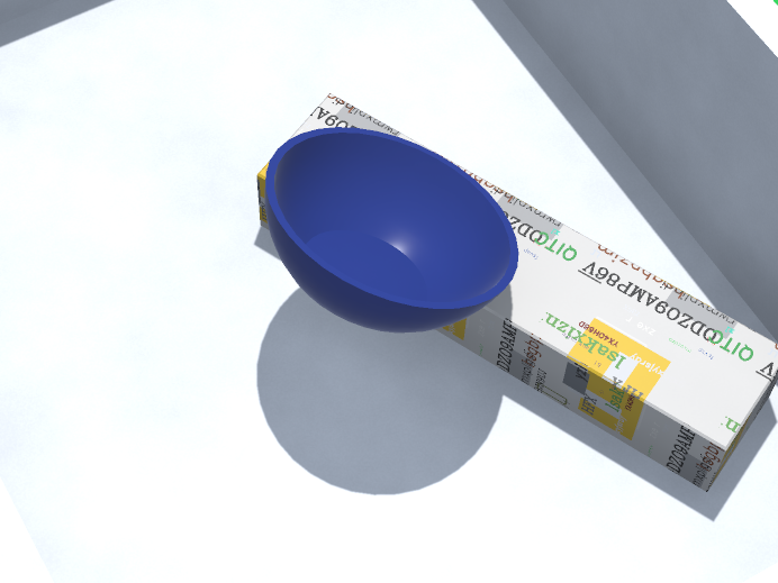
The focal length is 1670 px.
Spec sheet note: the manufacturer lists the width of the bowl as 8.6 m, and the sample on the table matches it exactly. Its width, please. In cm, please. It looks closer to 8.6 centimeters, so I'd double-check that 8.6 m.
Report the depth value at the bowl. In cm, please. It's 59 centimeters away.
